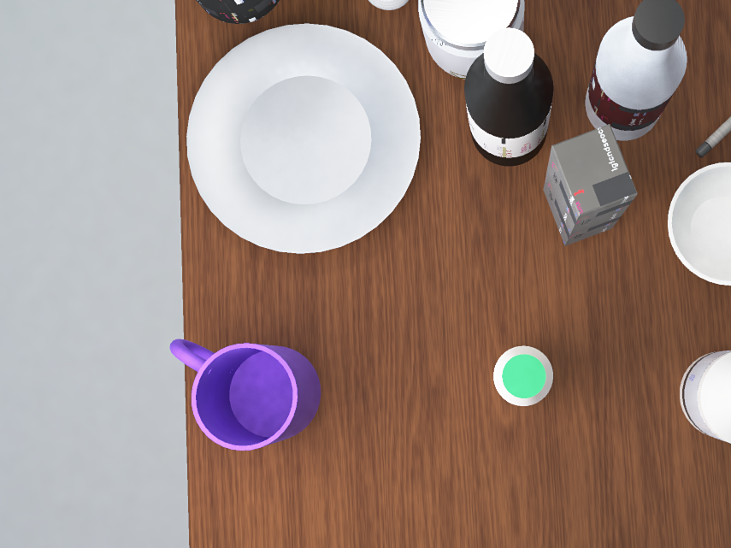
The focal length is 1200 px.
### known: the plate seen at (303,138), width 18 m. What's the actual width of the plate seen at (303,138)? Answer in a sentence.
That 18 m doesn't fit this picture. I'd estimate 18 centimeters.

